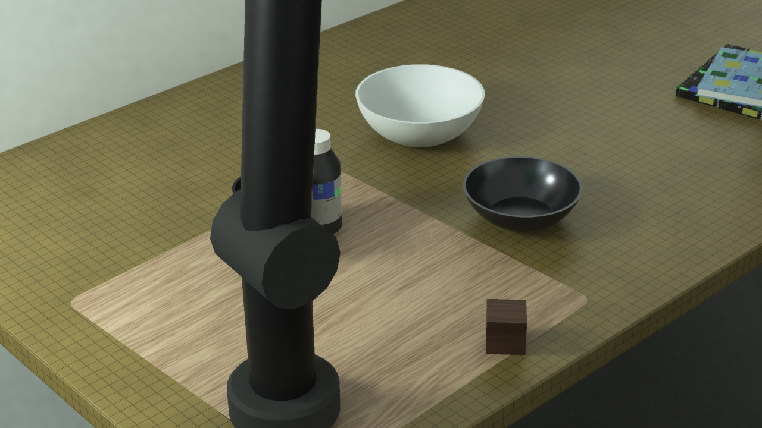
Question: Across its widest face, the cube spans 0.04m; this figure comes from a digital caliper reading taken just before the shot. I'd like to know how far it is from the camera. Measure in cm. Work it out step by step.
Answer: True span ≈ 4.0 cm (as stated)
Edges: (485, 326), (526, 327)
Apparent span = √((526 - 485)² + (327 - 326)²) = 41 px
Focal length ≈ 1440 px
Distance from the camera = focal length · true span / apparent span = 1440 · 4.0 / 41 = 140.5 cm
